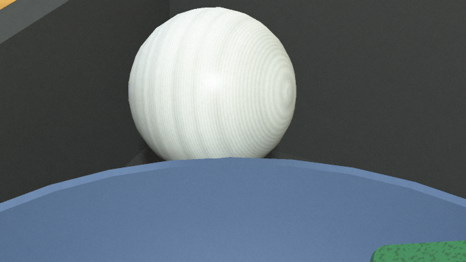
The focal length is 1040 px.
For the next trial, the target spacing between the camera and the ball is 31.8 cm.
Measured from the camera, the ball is 24.5 cm away.
